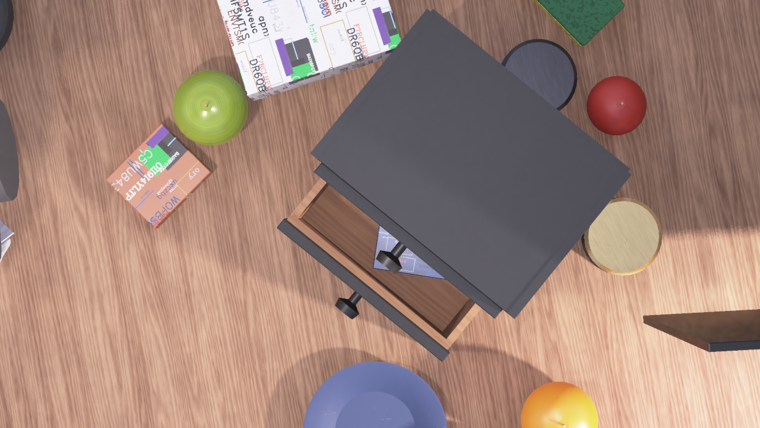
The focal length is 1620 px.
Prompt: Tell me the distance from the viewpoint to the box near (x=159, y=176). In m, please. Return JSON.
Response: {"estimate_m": 1.76}

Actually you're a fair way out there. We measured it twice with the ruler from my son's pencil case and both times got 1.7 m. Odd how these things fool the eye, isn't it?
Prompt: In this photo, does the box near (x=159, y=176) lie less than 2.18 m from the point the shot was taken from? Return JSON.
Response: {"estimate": true}

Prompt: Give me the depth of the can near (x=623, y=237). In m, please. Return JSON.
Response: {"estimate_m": 1.69}

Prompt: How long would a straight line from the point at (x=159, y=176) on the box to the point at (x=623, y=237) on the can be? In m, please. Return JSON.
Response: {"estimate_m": 0.49}

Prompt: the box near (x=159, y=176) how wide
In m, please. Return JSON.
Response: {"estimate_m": 0.08}

